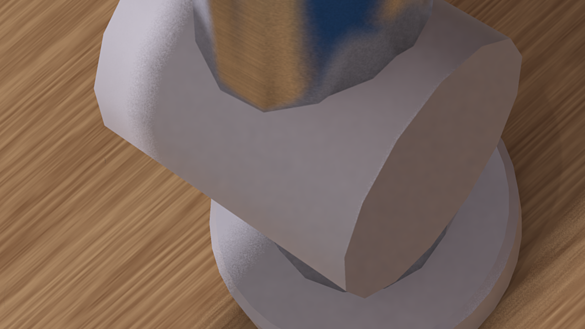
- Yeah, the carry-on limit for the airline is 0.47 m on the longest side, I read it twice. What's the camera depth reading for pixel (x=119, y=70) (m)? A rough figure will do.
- Maybe 0.52 m.
